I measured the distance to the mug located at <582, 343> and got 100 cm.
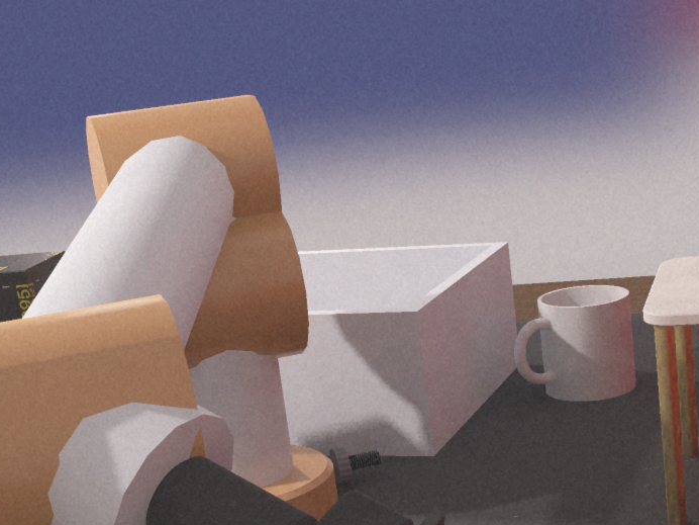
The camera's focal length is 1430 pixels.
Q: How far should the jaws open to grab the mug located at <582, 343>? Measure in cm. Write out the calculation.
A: Depth = 100.0 cm (given)
Opposite edges: (514, 348), (631, 339)
Size in the image = sqrt((631 - 514)^2 + (348 - 339)^2) = 117 px
Real size = depth * size in the image / focal length = 100.0 * 117 / 1430 = 8.2 cm
